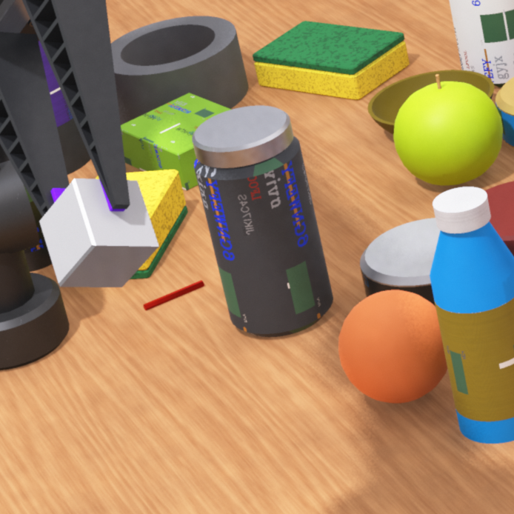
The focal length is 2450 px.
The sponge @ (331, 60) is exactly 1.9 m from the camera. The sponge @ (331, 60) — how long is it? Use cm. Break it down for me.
Depth: about 190.0 cm (your figure)
Opposite edges: (257, 51), (403, 69)
Size in the image = sqrt((403 - 257)^2 + (69 - 51)^2) = 147 px
Actual size = depth * size in the image / focal length = 190.0 * 147 / 2450 = 11.4 cm
